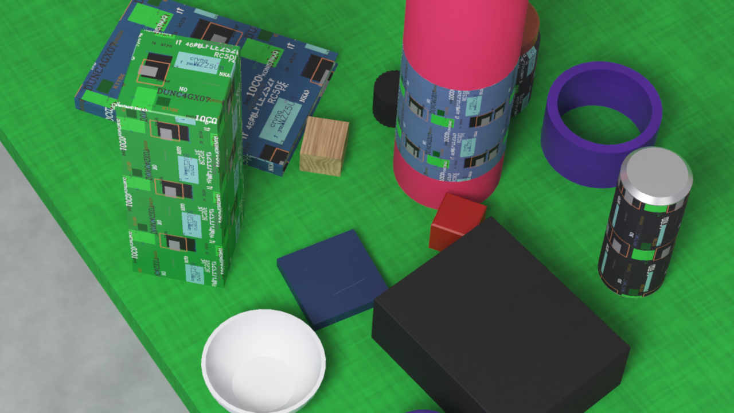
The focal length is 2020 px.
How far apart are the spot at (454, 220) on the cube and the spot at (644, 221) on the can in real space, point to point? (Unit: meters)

Approximately 0.16 m

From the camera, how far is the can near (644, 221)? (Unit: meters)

Approximately 1.47 m

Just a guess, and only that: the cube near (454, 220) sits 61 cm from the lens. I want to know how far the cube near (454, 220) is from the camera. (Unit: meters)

Approximately 1.56 m

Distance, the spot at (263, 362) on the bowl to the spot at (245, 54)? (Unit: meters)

Approximately 0.29 m

